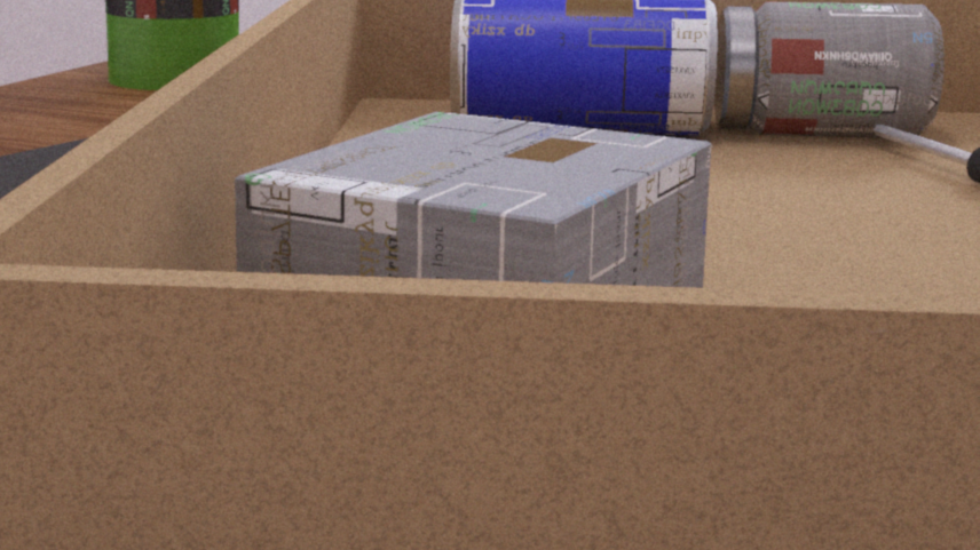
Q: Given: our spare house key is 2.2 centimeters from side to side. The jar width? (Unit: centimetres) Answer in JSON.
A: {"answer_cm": 6.1}
